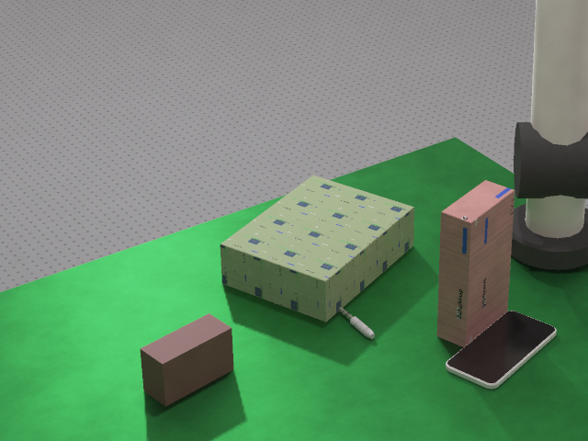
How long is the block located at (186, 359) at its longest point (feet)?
Approximately 0.4 feet

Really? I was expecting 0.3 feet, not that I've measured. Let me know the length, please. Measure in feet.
Approximately 0.4 feet

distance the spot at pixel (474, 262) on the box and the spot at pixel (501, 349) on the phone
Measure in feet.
Approximately 0.4 feet

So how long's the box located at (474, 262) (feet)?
Approximately 0.6 feet

